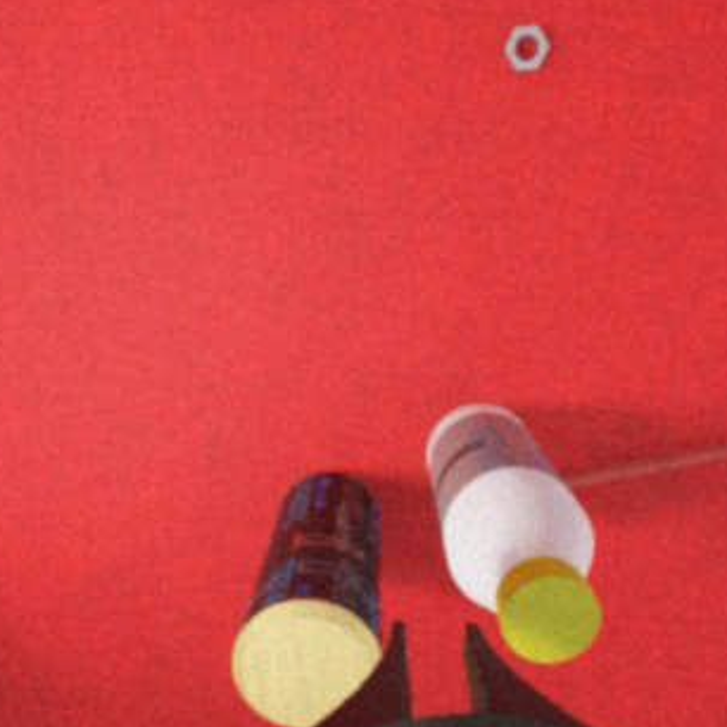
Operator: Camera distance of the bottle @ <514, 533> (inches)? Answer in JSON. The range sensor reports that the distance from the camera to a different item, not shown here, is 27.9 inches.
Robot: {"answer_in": 9}
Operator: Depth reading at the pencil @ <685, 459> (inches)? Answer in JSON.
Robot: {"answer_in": 13.7}
